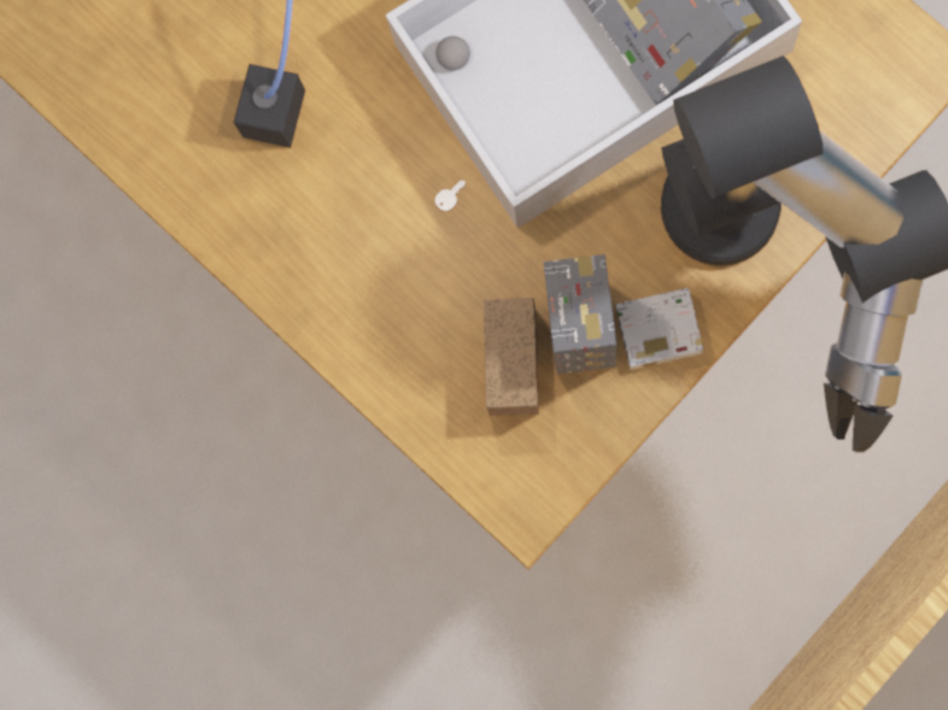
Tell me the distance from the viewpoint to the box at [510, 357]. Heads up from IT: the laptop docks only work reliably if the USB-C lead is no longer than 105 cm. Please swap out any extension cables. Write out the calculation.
Physical size ≈ 5.6 cm
Endpoints: (486, 357), (537, 355)
Size in the image = √((537 - 486)² + (357 - 355)²) = 51 px
Focal length ≈ 2340 px
Depth = focal length × physical size / size in the image = 2340 × 5.6 / 51 = 256.9 cm
